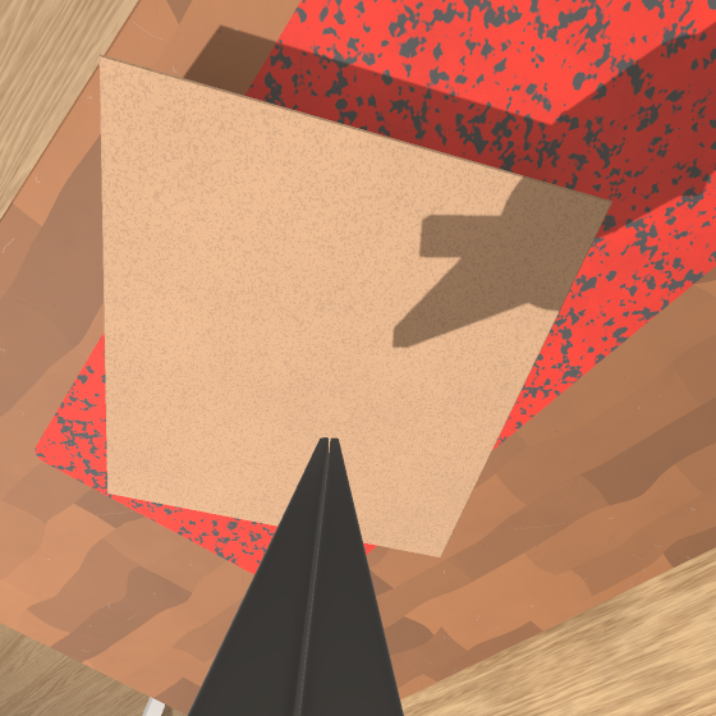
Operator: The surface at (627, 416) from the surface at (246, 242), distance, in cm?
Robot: 26.9
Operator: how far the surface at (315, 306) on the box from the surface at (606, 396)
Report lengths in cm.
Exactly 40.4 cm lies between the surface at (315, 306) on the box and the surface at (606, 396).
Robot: 40.4
